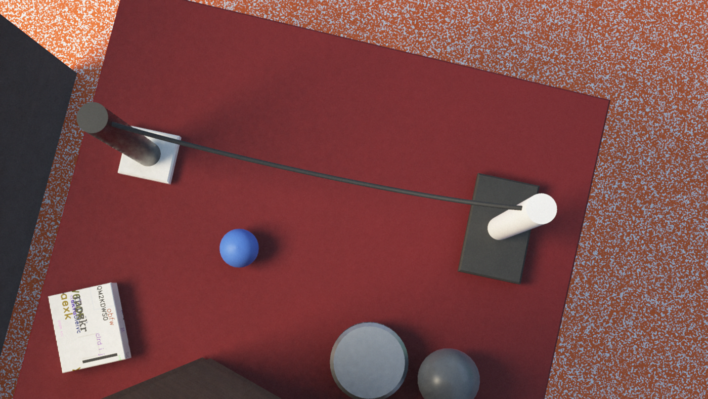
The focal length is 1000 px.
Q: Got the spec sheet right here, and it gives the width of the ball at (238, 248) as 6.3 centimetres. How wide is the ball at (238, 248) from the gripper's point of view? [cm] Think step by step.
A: Actual size = 6.3 cm (as stated)
So the width is 6.3 cm.
